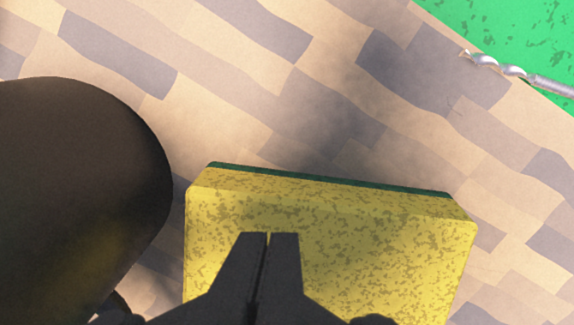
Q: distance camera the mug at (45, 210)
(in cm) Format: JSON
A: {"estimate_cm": 8.7}
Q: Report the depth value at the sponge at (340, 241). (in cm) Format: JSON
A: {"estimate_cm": 12.4}
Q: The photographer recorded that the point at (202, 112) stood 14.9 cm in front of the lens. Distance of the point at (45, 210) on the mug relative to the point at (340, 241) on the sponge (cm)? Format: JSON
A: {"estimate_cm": 9.4}
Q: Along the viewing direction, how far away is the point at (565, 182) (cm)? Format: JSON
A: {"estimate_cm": 14.8}
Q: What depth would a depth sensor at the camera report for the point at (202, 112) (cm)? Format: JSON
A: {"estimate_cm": 14.9}
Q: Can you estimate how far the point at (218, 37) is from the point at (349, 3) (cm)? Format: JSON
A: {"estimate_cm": 5.5}
